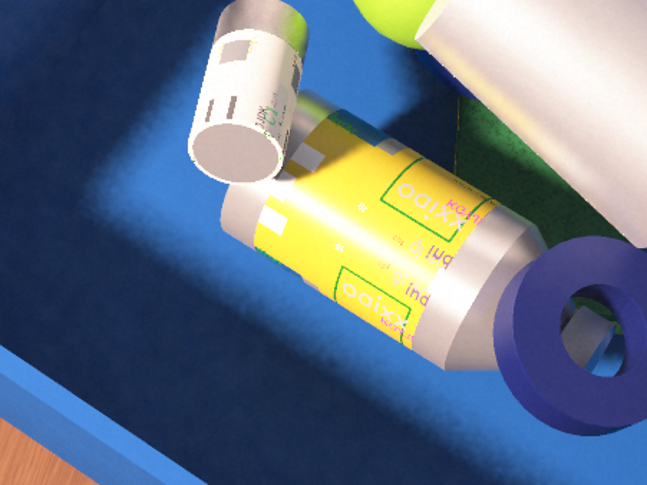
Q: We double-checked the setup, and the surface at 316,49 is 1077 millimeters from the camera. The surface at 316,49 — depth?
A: 1077 millimeters
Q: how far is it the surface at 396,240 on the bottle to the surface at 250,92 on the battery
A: 94 millimeters
